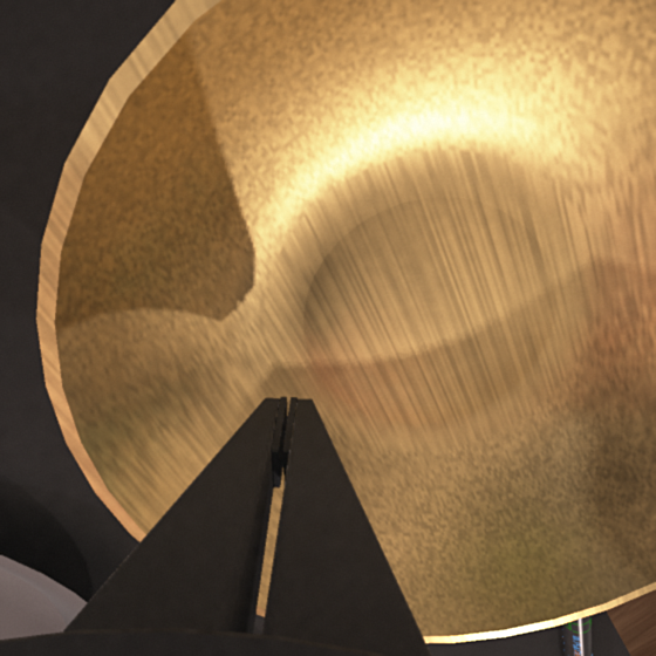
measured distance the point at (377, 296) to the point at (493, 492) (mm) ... 72
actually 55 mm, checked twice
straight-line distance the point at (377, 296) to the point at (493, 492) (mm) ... 55
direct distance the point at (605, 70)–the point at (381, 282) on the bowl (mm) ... 46
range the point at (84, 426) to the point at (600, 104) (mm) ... 92
